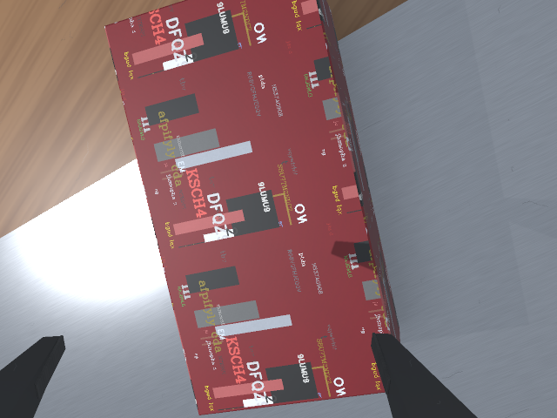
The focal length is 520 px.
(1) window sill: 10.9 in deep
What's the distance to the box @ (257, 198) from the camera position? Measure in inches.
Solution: 9.3
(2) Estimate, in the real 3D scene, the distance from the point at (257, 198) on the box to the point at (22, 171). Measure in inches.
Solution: 8.2
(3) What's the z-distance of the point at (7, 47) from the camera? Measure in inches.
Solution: 13.9
